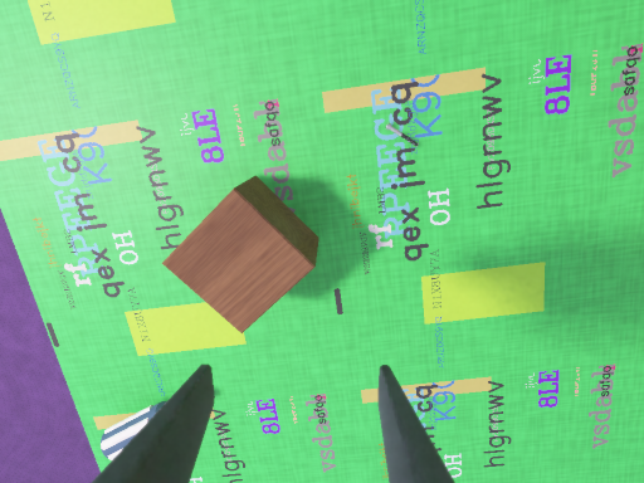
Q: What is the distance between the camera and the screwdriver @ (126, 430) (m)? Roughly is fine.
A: 0.3
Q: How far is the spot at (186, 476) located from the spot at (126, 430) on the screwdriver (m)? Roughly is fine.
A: 0.24
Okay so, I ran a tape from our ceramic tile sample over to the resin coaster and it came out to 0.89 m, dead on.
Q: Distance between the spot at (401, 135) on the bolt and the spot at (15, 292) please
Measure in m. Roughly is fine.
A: 1.53
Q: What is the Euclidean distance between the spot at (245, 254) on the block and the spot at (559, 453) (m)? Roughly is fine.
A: 0.32
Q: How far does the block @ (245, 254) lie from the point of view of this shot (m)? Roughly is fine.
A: 0.21
